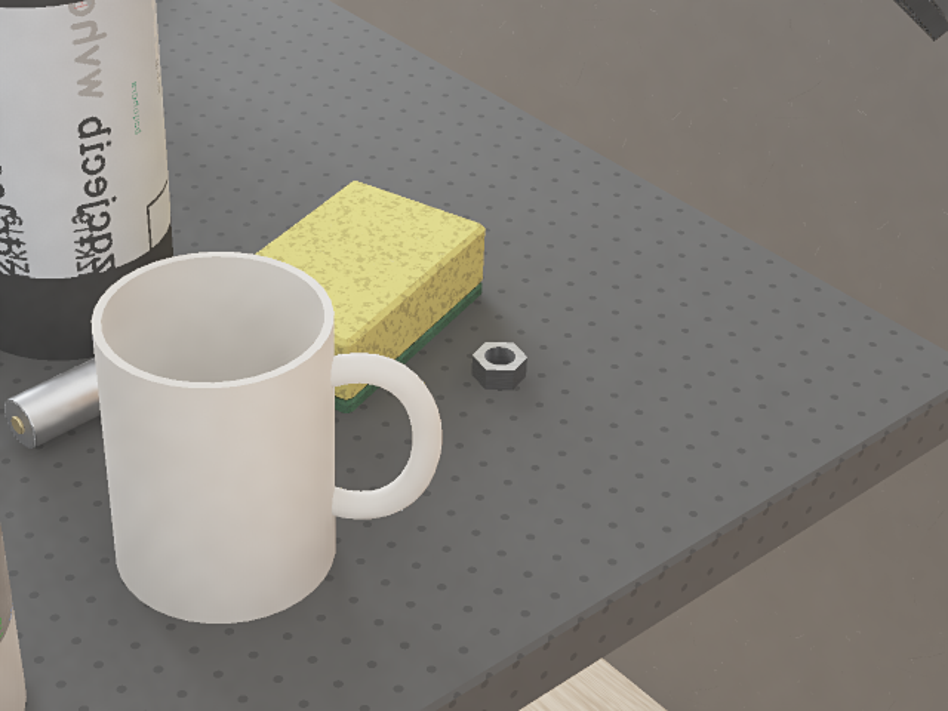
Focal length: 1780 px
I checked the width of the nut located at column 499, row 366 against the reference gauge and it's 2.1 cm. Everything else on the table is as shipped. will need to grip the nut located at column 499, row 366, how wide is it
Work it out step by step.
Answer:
Physical size ≈ 2.1 cm (from the question)
No estimate is needed, so the answer is 2.1 cm.
